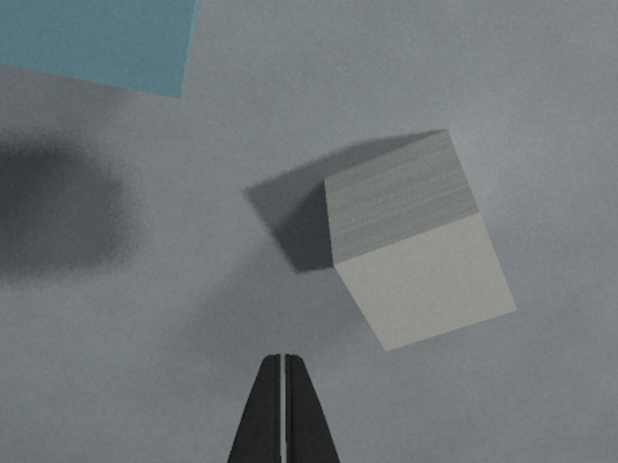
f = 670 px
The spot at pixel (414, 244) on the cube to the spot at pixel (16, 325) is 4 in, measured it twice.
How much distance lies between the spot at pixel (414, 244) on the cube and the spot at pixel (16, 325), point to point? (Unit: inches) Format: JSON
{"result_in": 4}
